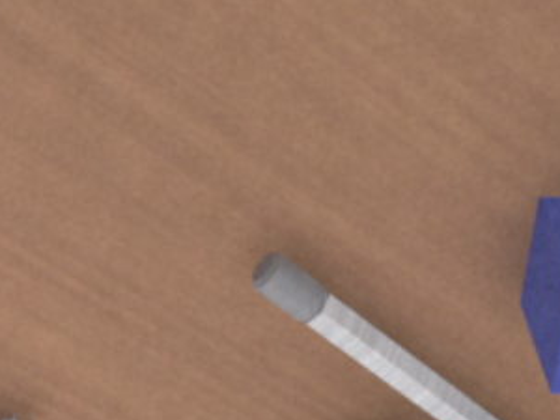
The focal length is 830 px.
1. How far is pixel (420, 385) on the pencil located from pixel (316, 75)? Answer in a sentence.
The Euclidean distance from pixel (420, 385) on the pencil to pixel (316, 75) measures 2.4 in.
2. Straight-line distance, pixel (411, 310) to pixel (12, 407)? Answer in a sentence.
In the real scene, pixel (411, 310) and pixel (12, 407) are separated by 3.2 in, point to point.
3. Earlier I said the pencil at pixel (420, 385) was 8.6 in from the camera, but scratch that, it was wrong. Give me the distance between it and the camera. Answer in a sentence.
Seen from the camera, the pencil at pixel (420, 385) lies at a depth of 6 in.
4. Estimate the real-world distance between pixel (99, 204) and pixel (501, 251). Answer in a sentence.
Taking depth into account, pixel (99, 204) and pixel (501, 251) are 2.7 in apart.
